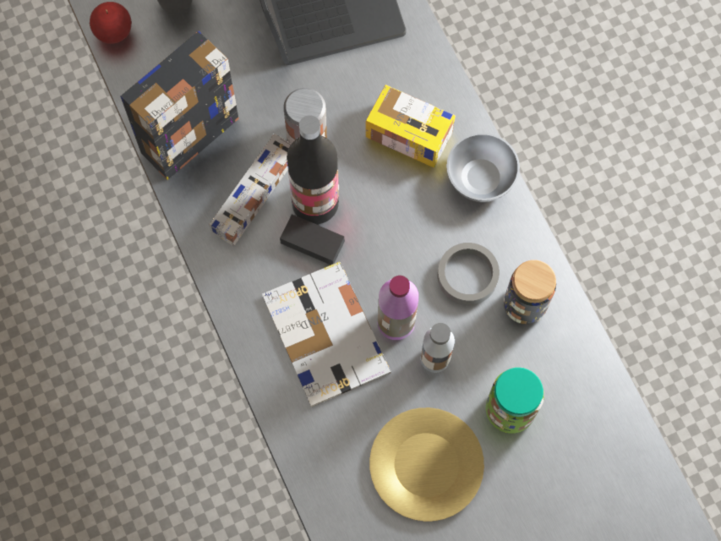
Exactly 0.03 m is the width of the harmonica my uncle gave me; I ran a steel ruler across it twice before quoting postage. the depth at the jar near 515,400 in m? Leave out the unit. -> 2.04
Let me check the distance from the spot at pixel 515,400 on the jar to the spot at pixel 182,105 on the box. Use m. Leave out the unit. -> 0.66
